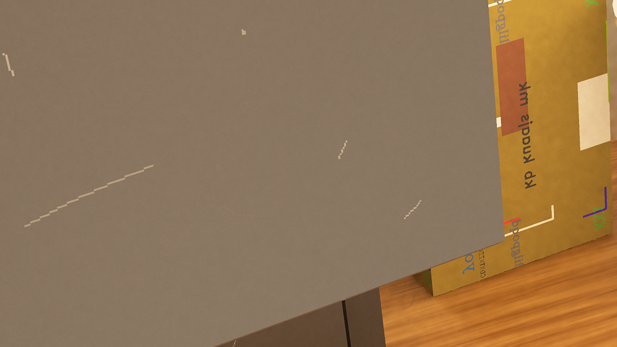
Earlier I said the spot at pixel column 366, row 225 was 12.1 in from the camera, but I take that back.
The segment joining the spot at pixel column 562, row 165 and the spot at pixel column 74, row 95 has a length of 10.8 in.
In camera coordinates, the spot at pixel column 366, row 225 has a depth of 11.8 in.
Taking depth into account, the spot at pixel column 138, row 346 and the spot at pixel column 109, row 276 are 0.7 in apart.
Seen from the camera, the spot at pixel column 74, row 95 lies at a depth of 10.3 in.
